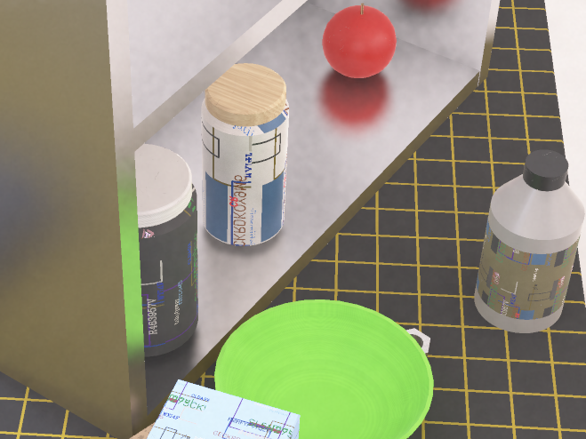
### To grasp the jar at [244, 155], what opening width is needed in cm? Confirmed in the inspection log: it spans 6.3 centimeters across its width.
For the jar at [244, 155], the width is 6.3 centimeters.

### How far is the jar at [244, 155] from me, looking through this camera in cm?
The distance from the camera to the jar at [244, 155] is 112.2 centimeters.

